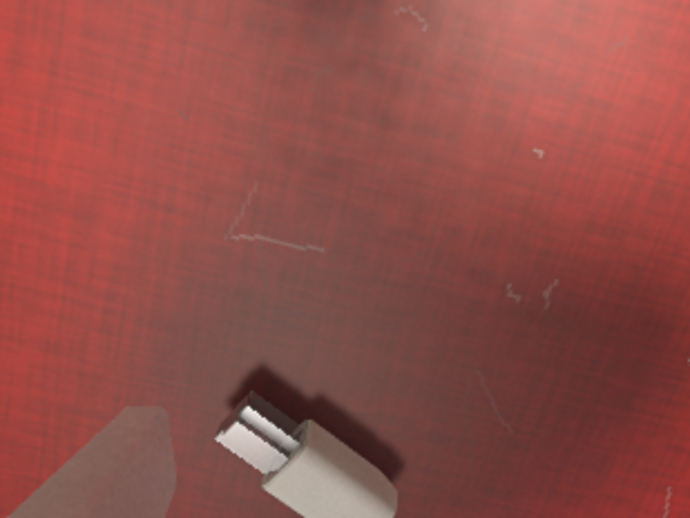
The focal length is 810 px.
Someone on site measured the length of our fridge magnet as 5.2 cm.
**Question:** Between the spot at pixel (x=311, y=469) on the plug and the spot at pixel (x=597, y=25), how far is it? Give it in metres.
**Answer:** roughly 0.111 m

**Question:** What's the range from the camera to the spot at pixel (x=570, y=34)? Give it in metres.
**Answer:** roughly 0.158 m

